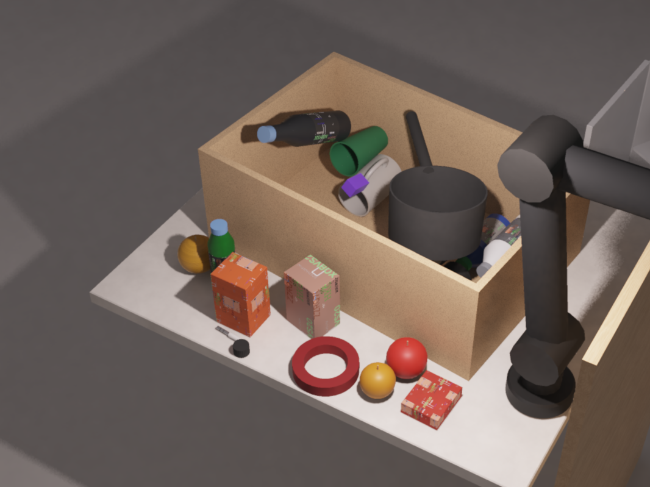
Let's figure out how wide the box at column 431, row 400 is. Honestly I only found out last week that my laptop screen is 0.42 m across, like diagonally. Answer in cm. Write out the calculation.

Distance from the camera ≈ 178.9 cm
Endpoints: (411, 389), (451, 409)
Size in the image = √((451 - 411)² + (409 - 389)²) = 45 px
Focal length ≈ 1080 px
True size = distance from the camera · size in the image / focal length = 178.9 · 45 / 1080 = 7.5 cm
